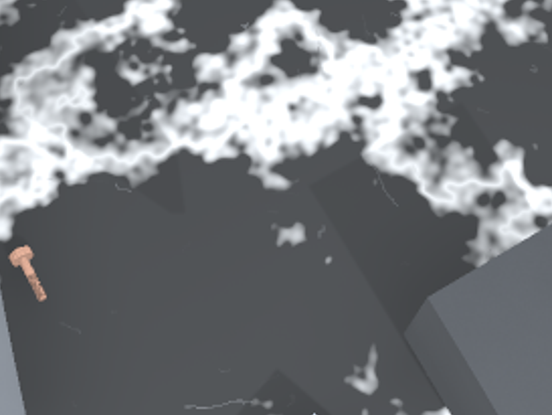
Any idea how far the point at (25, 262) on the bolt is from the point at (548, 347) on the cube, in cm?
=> 15.6
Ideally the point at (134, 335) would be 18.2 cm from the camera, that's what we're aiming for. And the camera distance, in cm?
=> 26.3
